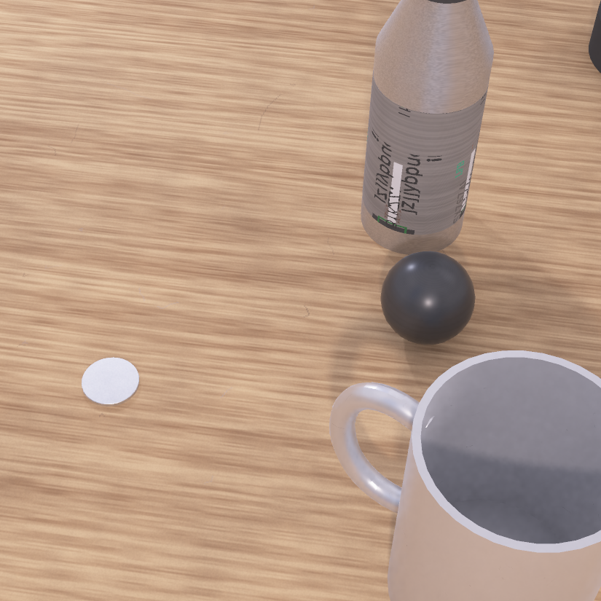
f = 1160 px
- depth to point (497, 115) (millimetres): 644
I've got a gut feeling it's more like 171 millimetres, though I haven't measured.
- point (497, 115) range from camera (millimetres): 644
